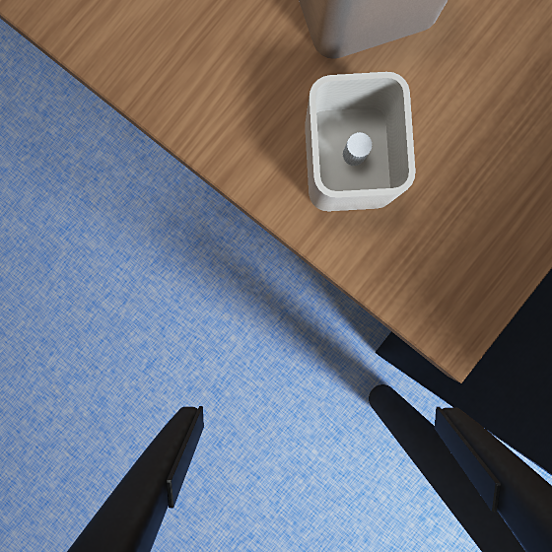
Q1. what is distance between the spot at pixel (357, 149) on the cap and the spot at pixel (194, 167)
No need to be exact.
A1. 6 in

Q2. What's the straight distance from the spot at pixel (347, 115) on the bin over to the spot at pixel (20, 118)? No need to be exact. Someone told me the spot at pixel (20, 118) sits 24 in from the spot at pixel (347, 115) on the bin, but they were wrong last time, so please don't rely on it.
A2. 49 in

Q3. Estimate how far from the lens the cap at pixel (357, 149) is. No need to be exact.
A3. 12 in

